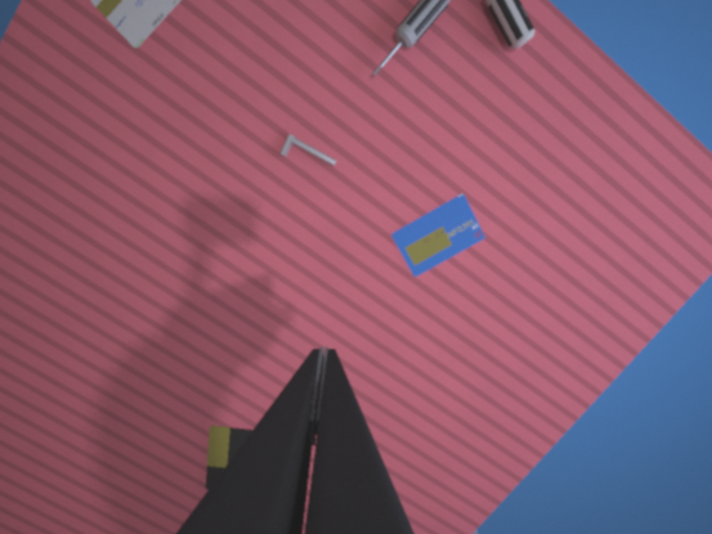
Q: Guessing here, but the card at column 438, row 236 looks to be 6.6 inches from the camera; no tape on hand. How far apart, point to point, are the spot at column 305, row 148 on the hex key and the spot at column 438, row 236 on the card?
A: About 6.3 inches apart.
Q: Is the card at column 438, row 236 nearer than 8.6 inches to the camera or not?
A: nope
